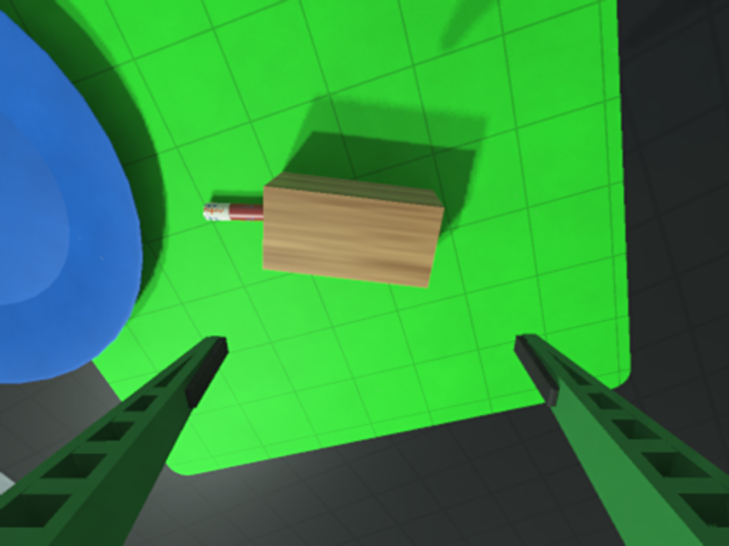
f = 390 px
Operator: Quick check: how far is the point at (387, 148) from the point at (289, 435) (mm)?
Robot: About 242 millimetres.
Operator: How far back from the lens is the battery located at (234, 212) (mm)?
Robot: About 233 millimetres.
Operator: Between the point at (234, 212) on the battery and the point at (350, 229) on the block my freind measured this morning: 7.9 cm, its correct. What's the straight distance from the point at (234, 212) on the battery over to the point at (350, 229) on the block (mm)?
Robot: 79 millimetres.
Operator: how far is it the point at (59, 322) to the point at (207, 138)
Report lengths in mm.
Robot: About 171 millimetres.
